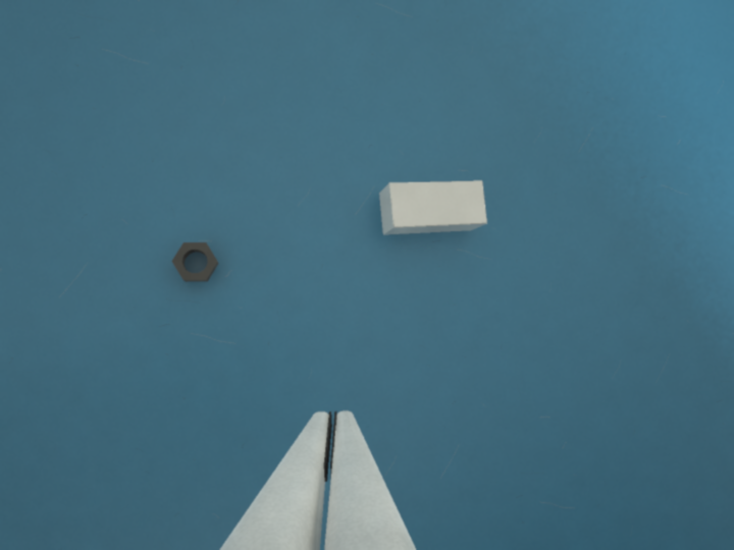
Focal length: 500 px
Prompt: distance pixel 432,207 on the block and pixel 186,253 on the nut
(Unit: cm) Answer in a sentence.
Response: I'd say 13.2cm.

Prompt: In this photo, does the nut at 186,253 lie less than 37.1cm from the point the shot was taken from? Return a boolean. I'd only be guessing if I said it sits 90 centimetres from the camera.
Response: True

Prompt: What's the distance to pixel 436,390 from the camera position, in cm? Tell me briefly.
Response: Roughly 28.8cm.

